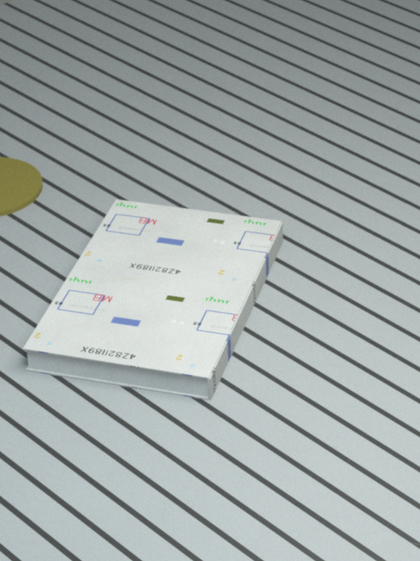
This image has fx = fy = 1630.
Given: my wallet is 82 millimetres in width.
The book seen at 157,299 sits 1136 millimetres from the camera.
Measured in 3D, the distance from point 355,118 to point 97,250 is 297 millimetres.
